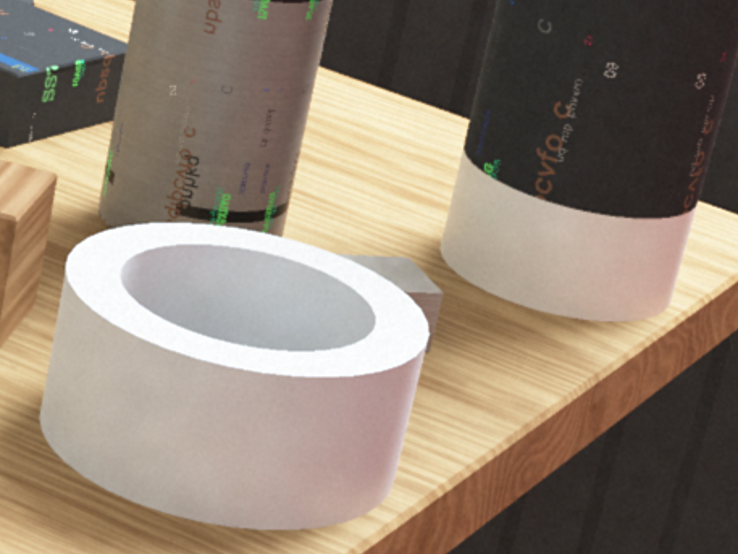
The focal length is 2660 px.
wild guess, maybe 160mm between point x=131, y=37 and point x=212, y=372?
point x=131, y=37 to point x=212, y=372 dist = 218mm.
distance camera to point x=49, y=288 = 873mm.
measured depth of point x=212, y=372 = 725mm.
